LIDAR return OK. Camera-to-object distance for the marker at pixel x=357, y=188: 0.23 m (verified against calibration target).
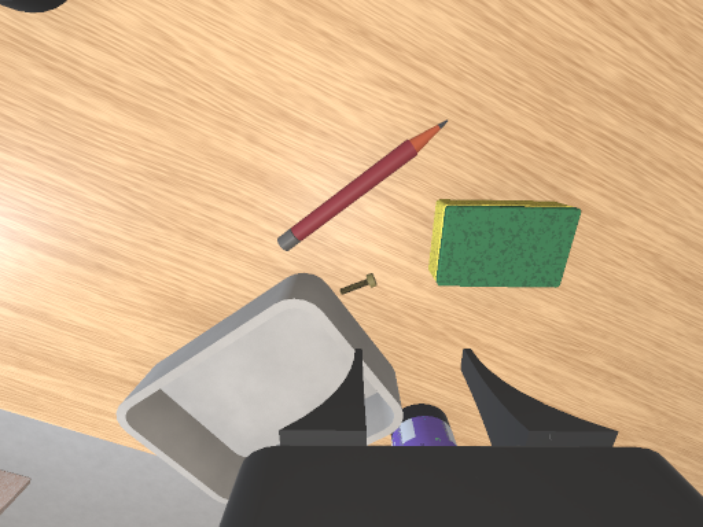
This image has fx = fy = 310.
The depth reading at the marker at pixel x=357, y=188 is 0.23 m.
